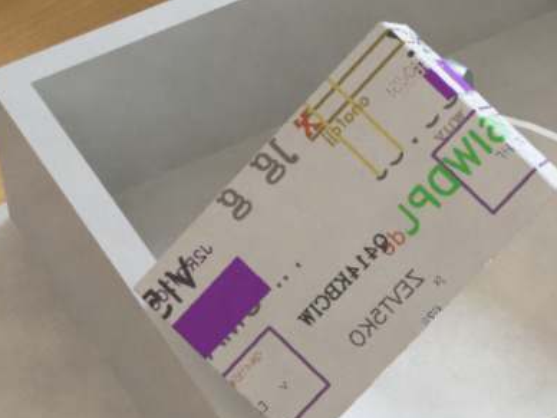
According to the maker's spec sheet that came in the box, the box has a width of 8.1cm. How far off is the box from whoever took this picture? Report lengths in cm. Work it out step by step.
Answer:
Actual span ≈ 8.1 cm, as given
Edges: (261, 149), (435, 316)
Span in the image = √((435 - 261)² + (316 - 149)²) = 241 px
Focal length ≈ 2420 px
Depth = focal length × actual span / span in the image = 2420 × 8.1 / 241 = 81.3 cm
